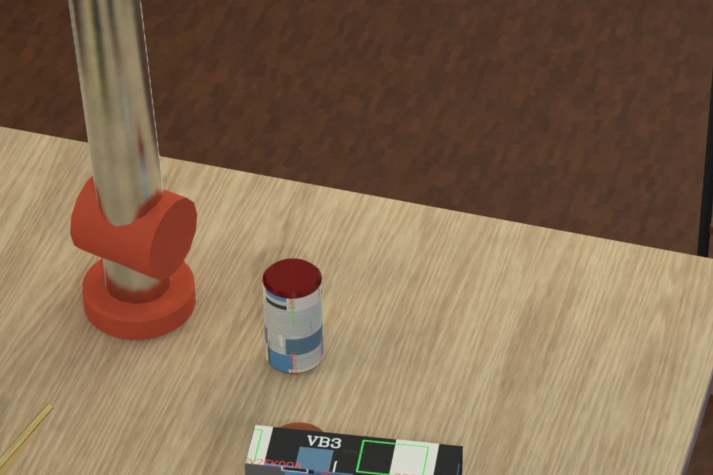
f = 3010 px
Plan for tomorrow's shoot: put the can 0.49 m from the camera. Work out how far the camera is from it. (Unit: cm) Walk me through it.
Real size: about 6.4 cm
Opposite edges: (264, 317), (322, 314)
Apparent size = sqrt((322 - 264)^2 + (317 - 314)^2) = 58 px
Distance = focal length * real size / apparent size = 3010 * 6.4 / 58 = 332.1 cm
